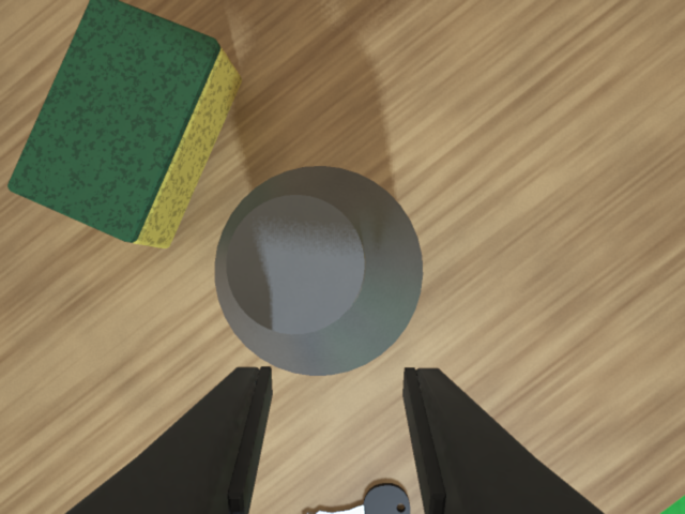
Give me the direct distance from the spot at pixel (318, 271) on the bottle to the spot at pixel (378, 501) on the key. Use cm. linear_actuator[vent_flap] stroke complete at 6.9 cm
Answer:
About 16.1 cm apart.
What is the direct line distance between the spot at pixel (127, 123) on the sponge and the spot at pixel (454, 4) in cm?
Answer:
Roughly 15.9 cm in a straight line.
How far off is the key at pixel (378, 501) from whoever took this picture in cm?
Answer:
22.6 cm, roughly.
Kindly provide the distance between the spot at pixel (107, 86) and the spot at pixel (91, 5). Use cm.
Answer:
Somewhere around 3.5 cm.
